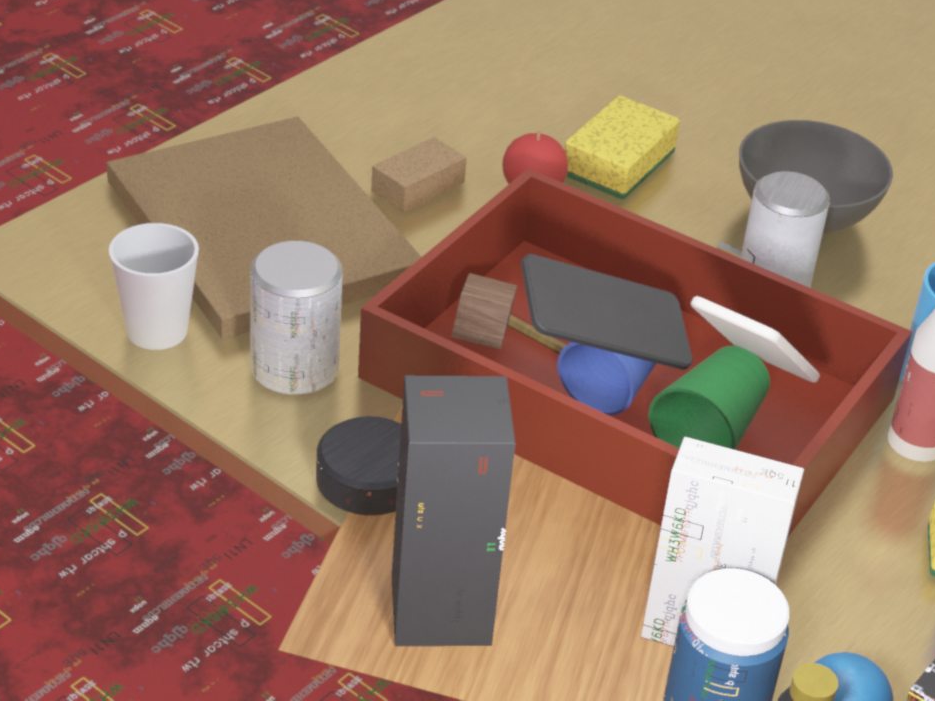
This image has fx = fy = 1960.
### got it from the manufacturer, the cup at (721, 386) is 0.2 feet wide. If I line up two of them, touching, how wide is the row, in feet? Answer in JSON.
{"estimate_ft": 0.4}

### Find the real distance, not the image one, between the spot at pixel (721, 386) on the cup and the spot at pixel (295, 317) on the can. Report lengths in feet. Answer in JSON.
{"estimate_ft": 1}

